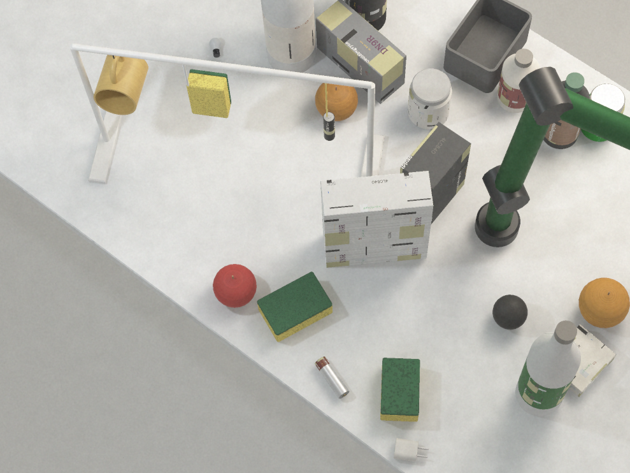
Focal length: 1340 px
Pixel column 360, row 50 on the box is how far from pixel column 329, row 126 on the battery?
0.22 meters

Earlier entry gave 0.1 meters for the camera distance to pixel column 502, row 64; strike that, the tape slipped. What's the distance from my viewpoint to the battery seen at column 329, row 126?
2.14 meters

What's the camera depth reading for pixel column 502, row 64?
2.32 meters

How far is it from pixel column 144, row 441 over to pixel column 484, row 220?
1.15 meters

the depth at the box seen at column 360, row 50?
2.3 meters

